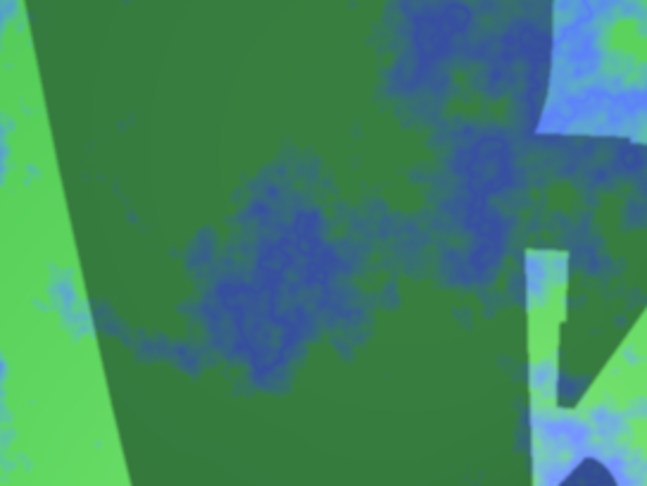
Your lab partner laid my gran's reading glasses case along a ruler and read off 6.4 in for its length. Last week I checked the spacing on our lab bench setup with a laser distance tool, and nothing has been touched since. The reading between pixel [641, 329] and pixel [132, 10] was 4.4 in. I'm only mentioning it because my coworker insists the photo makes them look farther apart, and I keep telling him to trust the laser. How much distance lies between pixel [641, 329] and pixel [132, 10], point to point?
4.4 in

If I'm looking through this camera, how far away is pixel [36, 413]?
5.6 in

